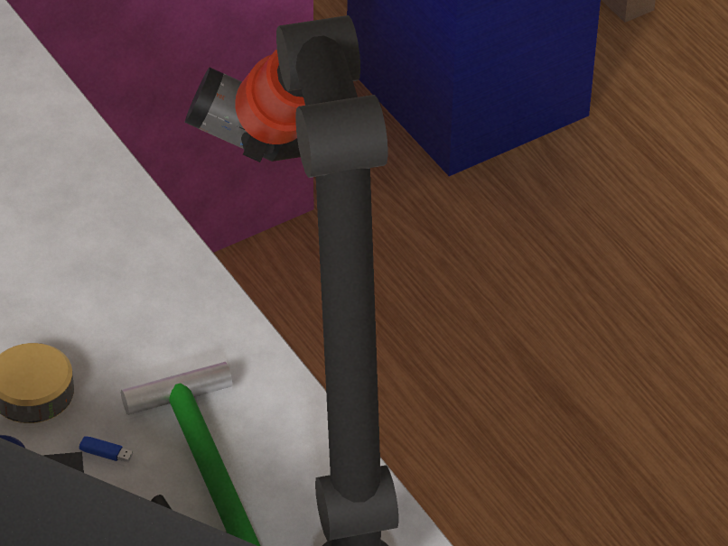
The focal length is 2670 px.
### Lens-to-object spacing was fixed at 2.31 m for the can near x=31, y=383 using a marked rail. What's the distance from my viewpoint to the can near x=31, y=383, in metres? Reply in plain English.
That's given as 2.31 m.

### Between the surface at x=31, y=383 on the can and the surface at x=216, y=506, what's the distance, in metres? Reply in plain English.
It comes to 0.21 m.

